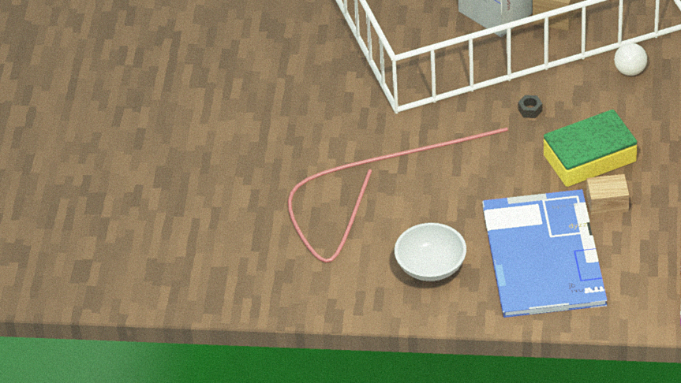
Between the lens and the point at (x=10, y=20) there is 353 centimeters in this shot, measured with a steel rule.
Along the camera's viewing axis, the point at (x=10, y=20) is 353 centimeters out.
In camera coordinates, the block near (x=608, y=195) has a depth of 323 centimeters.
